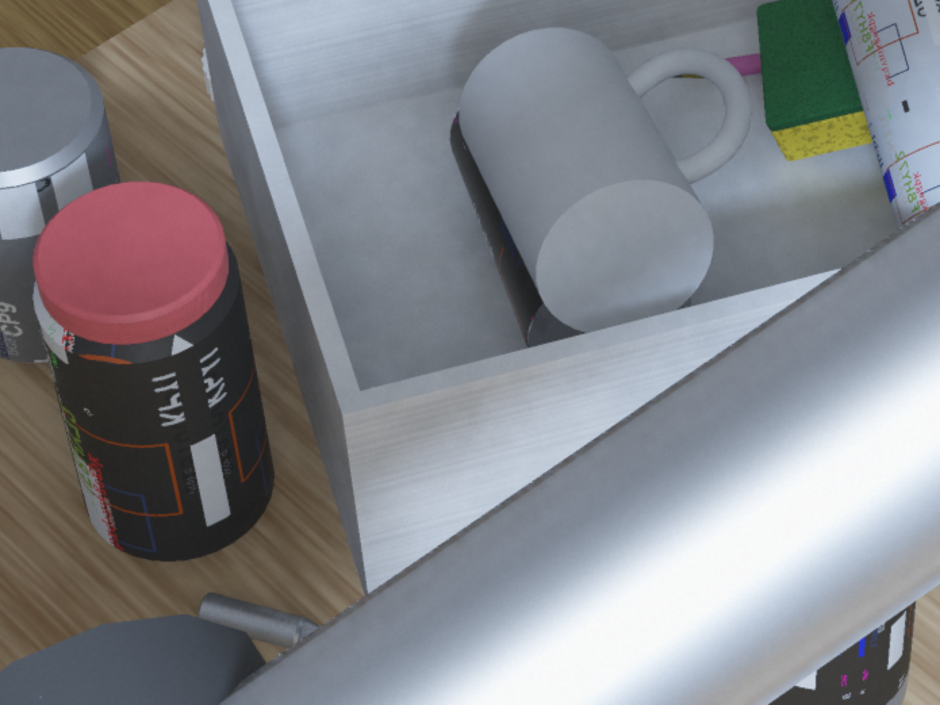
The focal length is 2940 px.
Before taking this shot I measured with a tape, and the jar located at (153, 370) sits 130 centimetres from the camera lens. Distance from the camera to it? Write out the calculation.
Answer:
Depth = 130.0 cm (from the question)
There's nothing to calculate: the depth is 130.0 cm.
